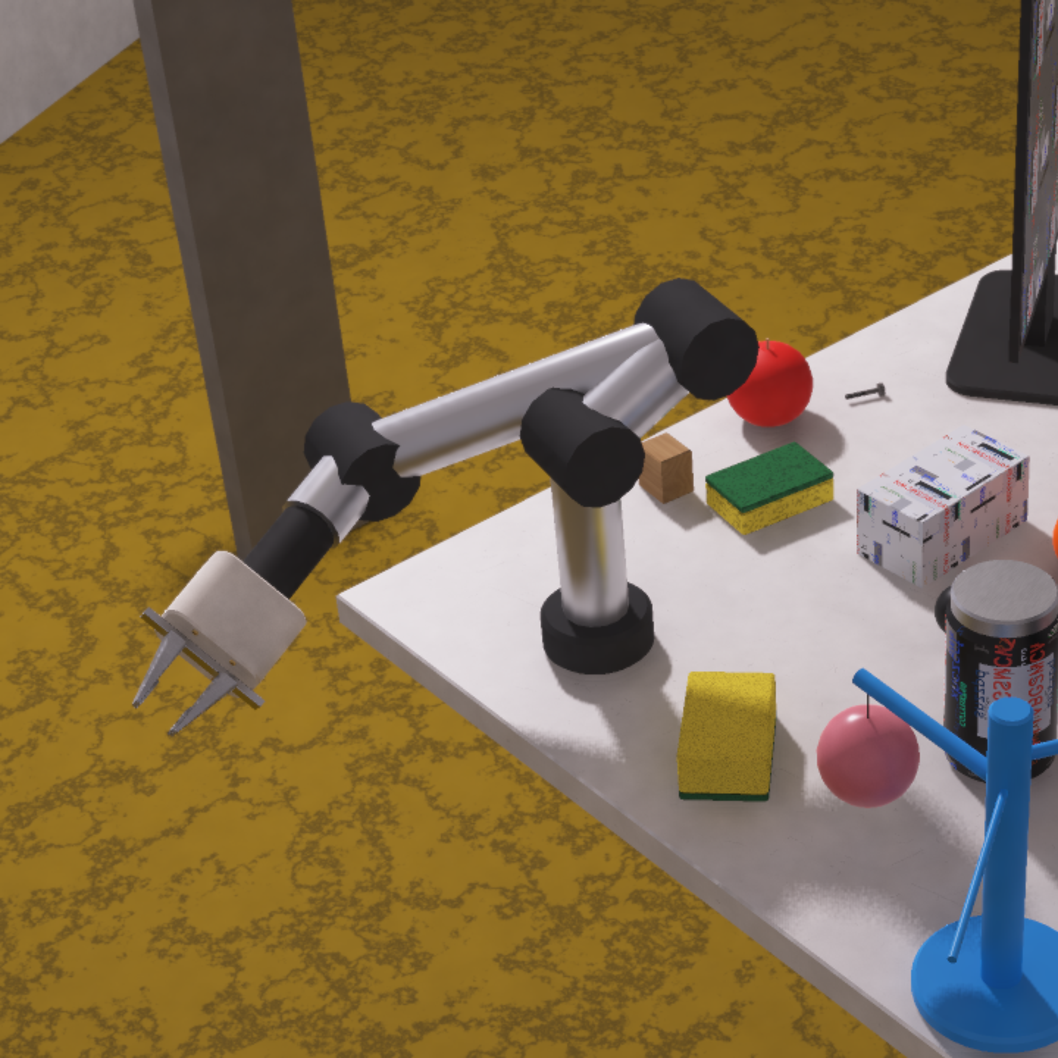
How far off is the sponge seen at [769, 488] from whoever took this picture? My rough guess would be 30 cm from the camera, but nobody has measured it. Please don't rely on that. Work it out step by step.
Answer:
True size ~ 9.9 cm
Edge pixels: (714, 509), (824, 466)
Size in the image = sqrt((824 - 714)**2 + (509 - 466)**2) = 118 px
Focal length ~ 2430 px
Distance = focal length * true size / size in the image = 2430 * 9.9 / 118 = 203.9 cm
